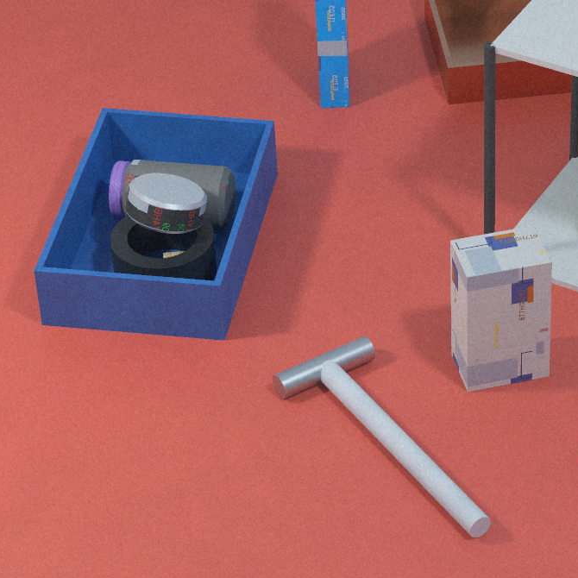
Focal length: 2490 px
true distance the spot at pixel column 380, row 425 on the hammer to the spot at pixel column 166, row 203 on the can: 36 centimeters
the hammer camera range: 252 centimeters
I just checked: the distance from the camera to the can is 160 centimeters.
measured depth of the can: 160 centimeters
